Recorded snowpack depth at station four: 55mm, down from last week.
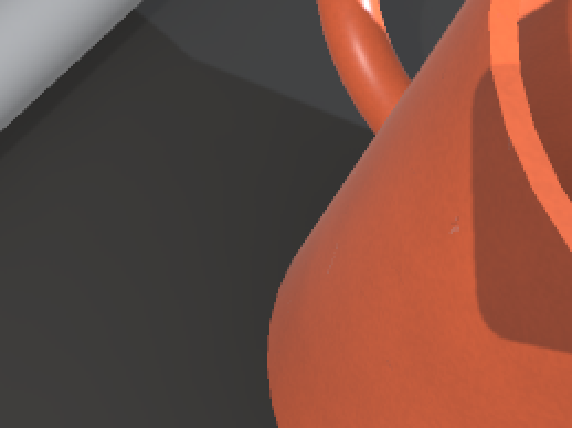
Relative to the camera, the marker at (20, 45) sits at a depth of 181mm.
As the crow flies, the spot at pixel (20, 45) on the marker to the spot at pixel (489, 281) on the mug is 95mm.
